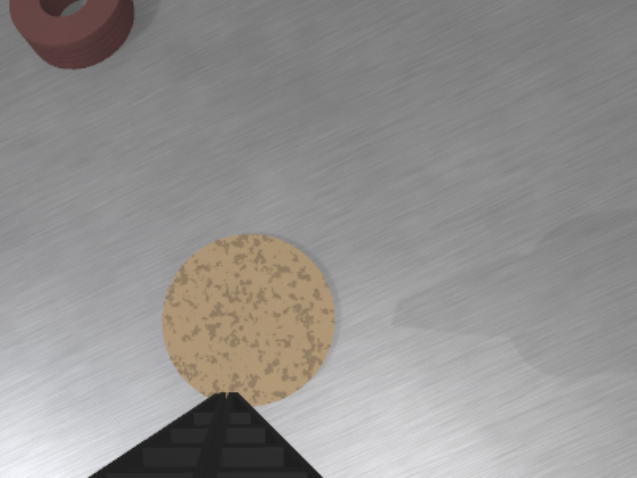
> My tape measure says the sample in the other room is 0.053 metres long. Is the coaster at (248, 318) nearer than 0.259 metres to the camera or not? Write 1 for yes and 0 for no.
1
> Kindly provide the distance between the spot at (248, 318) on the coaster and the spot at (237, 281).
0.02 metres or so.
